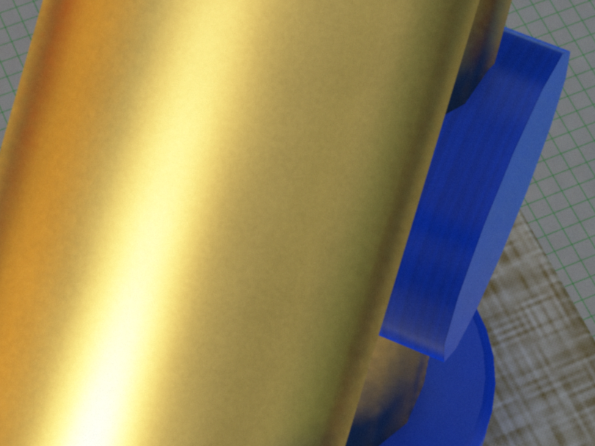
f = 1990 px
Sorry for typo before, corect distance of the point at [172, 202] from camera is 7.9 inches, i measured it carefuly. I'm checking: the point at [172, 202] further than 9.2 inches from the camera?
No
